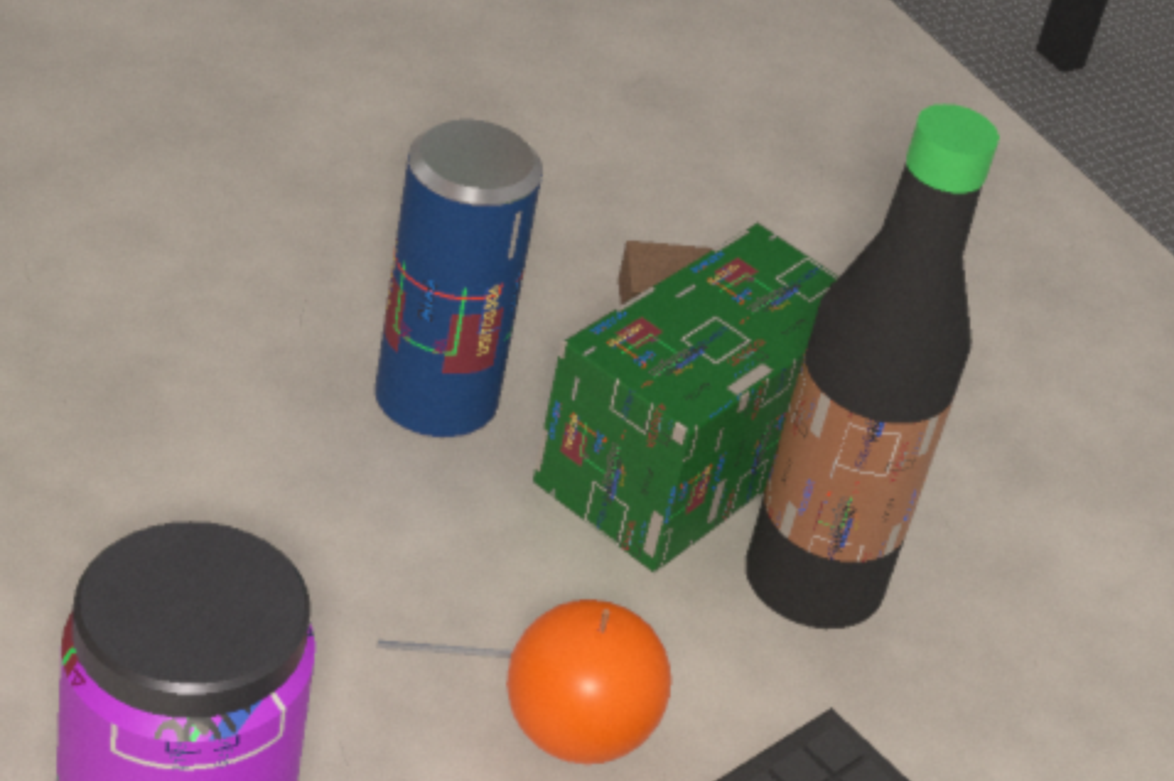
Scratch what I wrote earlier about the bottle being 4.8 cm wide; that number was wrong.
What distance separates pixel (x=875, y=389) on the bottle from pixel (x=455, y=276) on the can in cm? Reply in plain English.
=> That's roughly 17.8 cm.
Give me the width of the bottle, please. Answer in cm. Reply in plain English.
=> I'd put it at 5.7 cm.
